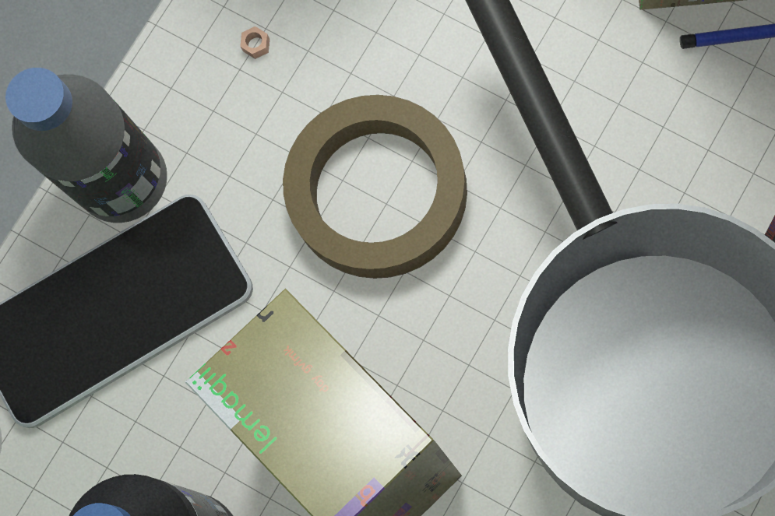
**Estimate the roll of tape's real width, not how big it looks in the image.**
0.107 metres

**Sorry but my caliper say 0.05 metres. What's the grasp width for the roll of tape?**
0.05 metres

